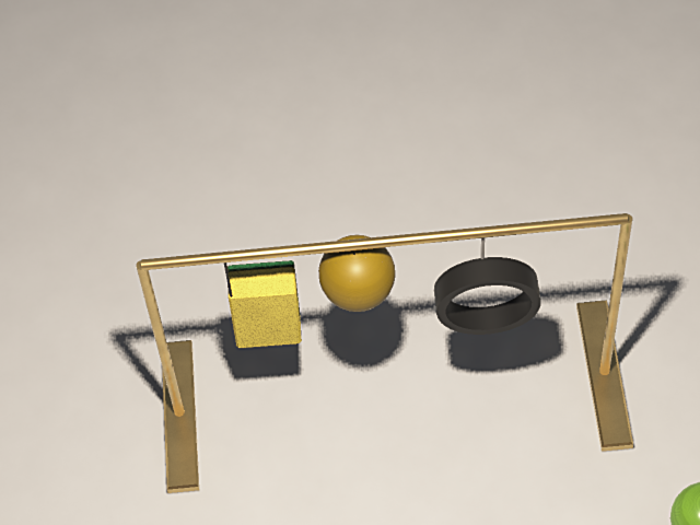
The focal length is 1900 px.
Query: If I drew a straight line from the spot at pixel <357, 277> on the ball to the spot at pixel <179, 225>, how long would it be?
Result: 0.39 m.
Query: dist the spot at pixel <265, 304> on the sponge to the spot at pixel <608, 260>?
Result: 0.42 m.
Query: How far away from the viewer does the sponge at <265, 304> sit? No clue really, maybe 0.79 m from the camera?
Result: 1.67 m.
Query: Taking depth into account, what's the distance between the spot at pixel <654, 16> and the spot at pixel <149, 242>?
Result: 0.61 m.
